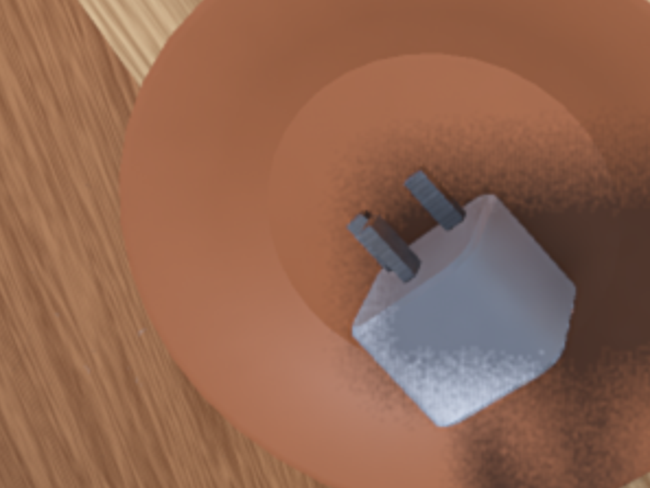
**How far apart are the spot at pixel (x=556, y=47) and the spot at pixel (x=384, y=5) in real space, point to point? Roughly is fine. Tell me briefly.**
~4 centimetres

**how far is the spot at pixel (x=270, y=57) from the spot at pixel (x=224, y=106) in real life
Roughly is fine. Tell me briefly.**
approx 2 centimetres

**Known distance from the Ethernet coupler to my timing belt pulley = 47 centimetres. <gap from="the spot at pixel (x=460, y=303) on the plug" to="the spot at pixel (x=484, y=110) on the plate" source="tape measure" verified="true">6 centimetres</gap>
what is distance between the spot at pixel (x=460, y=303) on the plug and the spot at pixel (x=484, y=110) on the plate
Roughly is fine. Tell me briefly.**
It comes to 6 centimetres.

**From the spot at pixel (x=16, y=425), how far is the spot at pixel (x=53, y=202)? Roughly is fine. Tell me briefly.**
I get 11 centimetres.

